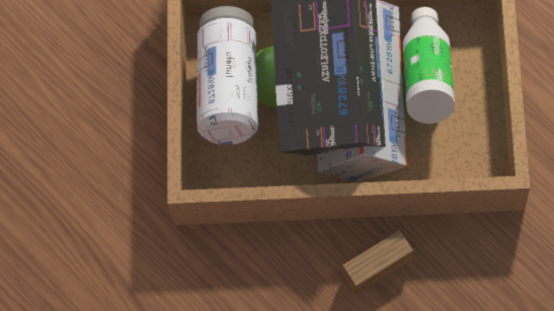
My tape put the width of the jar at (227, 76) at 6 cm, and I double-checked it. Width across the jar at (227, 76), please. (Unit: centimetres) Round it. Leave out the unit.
6
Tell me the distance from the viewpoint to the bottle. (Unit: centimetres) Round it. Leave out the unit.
197
